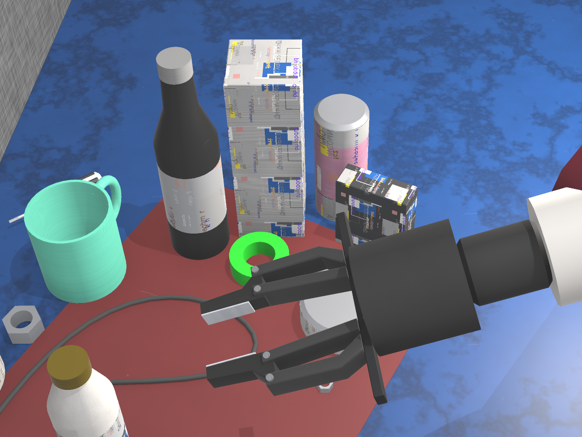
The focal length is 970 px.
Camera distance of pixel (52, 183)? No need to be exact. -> 105 centimeters
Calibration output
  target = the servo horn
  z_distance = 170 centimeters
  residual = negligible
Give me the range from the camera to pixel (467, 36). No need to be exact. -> 121 centimeters
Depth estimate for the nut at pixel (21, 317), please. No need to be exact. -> 92 centimeters
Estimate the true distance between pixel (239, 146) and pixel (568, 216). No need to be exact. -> 41 centimeters
